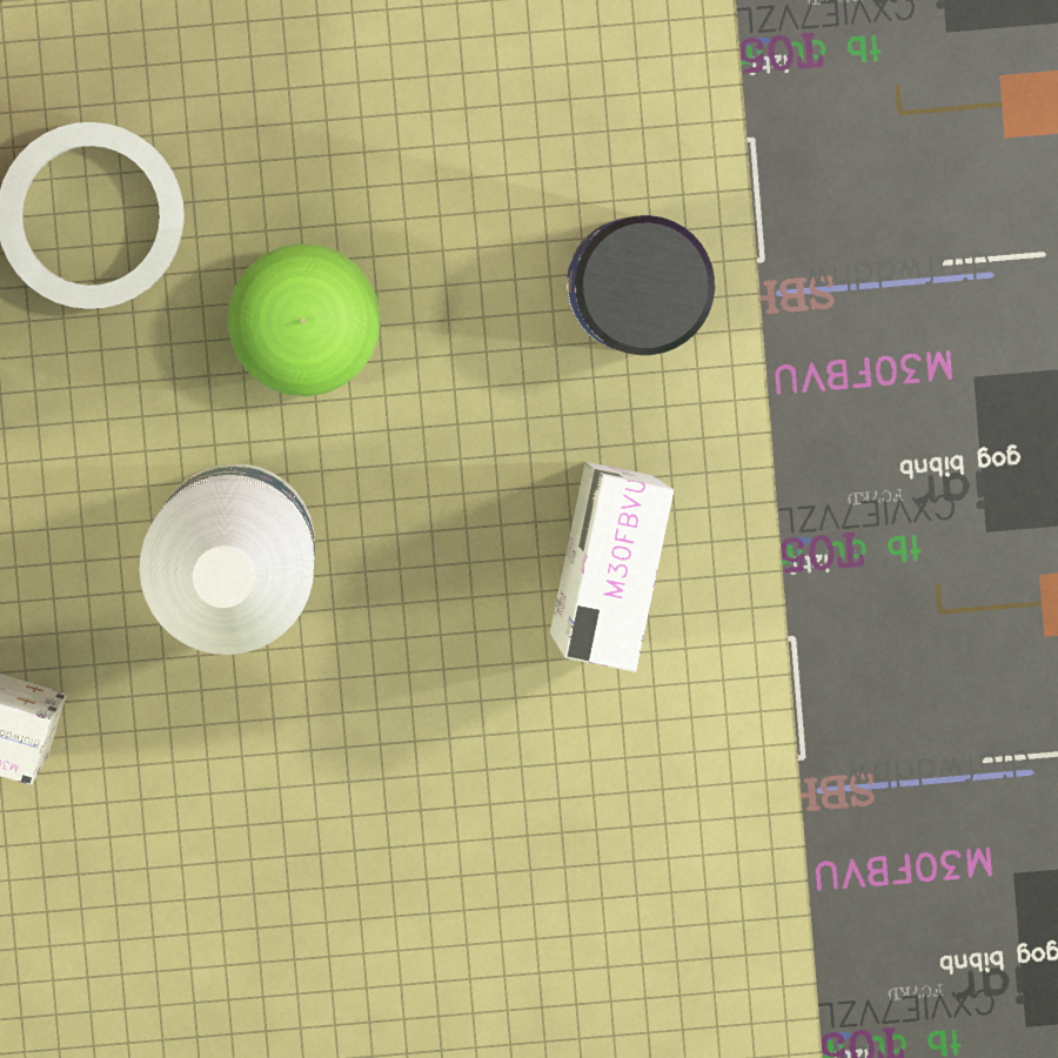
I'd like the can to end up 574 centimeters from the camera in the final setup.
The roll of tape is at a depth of 280 centimeters.
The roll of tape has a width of 10 centimeters.
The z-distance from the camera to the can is 271 centimeters.
